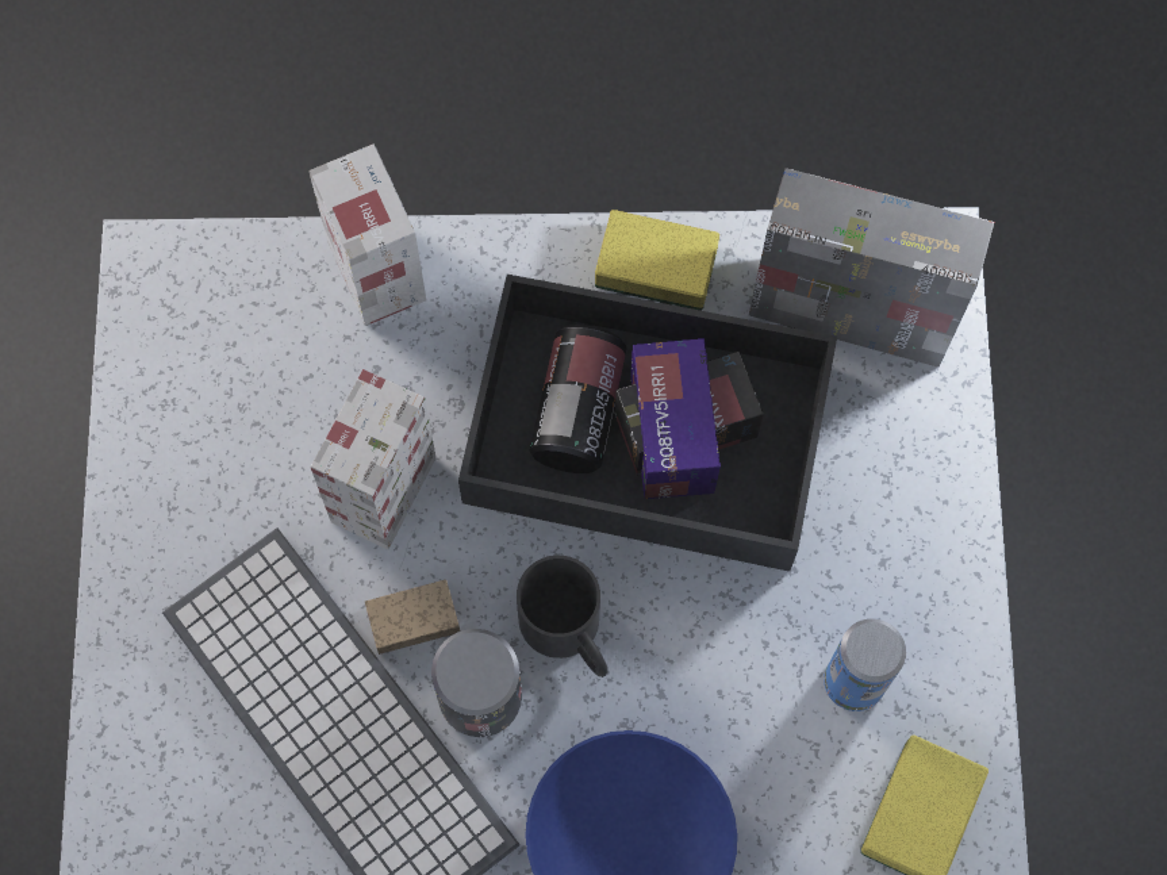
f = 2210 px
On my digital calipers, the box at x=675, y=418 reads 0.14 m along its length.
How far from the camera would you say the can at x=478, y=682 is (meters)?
1.88 m
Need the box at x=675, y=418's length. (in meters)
0.14 m
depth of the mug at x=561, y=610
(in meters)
2 m
